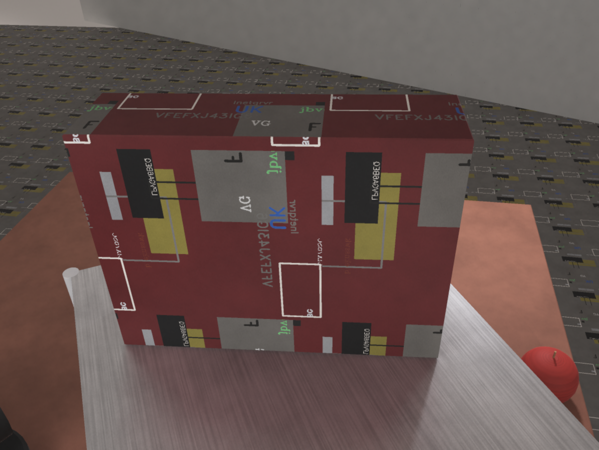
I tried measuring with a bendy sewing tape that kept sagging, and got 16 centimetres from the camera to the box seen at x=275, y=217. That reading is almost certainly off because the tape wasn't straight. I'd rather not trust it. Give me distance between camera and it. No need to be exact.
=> 35 centimetres.
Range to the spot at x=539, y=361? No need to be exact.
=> 69 centimetres.
